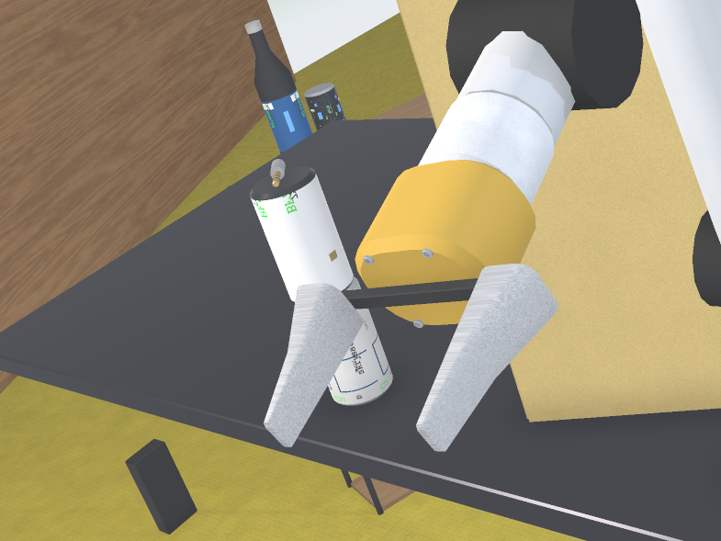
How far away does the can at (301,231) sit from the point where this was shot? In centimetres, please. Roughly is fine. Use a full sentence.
The camera sees the can at (301,231) at a depth of 106 centimetres.

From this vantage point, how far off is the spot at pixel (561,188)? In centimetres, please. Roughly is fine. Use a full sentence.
The camera is separated from the spot at pixel (561,188) by 90 centimetres.

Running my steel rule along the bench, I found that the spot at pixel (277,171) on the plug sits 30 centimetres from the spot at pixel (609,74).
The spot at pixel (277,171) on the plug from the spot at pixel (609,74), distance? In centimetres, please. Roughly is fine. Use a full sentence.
Between the spot at pixel (277,171) on the plug and the spot at pixel (609,74), the distance is 30 centimetres.

